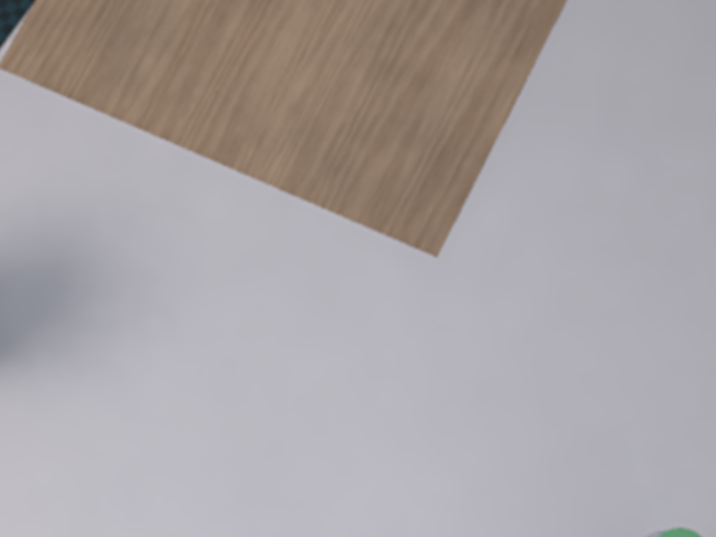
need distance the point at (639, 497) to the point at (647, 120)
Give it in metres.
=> 0.23
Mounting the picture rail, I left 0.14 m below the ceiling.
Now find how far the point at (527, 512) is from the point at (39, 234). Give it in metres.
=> 0.33
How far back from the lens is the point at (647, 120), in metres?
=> 1.67
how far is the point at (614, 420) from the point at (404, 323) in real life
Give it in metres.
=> 0.13
